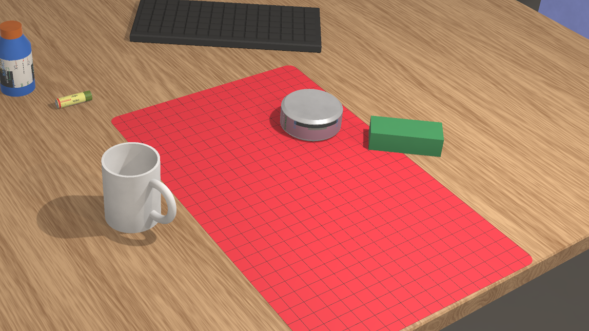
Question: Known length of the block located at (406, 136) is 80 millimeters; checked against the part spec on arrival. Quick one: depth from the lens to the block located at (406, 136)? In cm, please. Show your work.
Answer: True size ≈ 8.0 cm, as given
Opposite edges: (368, 132), (443, 140)
Size in the image = √((443 − 368)² + (140 − 132)²) = 75 px
Focal length ≈ 900 px
Distance from the camera = focal length × true size / size in the image = 900 × 8.0 / 75 = 96.0 cm
